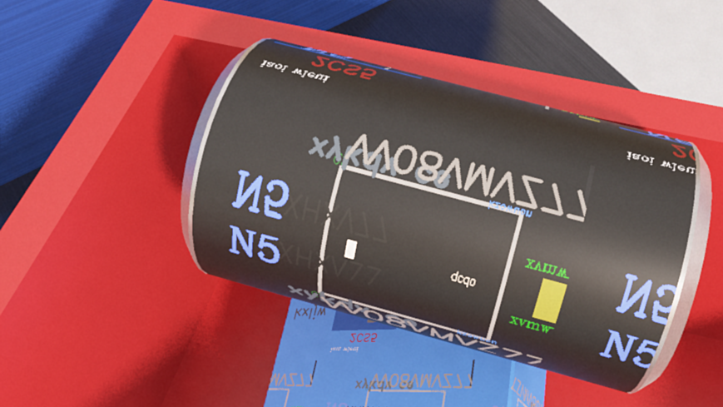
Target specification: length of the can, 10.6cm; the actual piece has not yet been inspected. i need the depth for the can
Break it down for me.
True size: about 12.1 cm
Endpoints: (189, 150), (699, 277)
Apparent size = sqrt((699 - 189)^2 + (277 - 150)^2) = 526 px
Focal length: about 820 px
Distance from the camera = focal length * true size / apparent size = 820 * 12.1 / 526 = 18.9 cm
